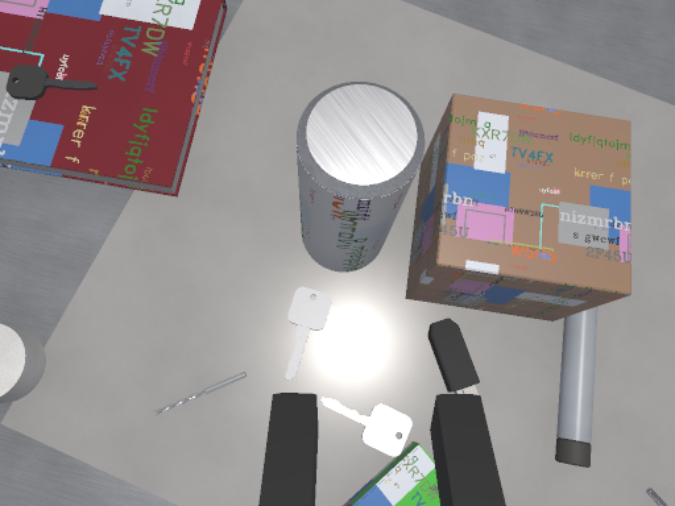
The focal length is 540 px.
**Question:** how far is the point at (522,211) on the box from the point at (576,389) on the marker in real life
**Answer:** 11.9 cm

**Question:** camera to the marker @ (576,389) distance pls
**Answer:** 30.9 cm

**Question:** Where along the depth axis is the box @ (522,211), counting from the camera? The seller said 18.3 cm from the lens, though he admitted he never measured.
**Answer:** 26.1 cm

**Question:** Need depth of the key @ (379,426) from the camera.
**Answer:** 31.2 cm

